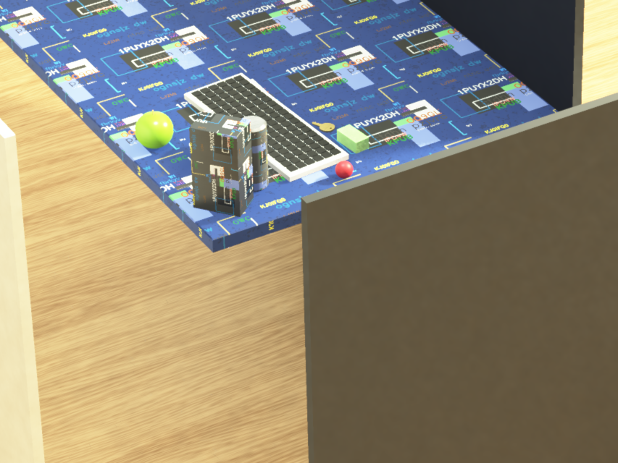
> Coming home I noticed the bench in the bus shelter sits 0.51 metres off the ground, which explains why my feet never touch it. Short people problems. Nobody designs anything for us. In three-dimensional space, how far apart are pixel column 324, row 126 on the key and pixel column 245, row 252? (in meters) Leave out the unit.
1
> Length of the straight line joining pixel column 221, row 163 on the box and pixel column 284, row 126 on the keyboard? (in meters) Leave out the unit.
0.3
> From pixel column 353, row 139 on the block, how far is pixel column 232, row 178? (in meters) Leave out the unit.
0.31
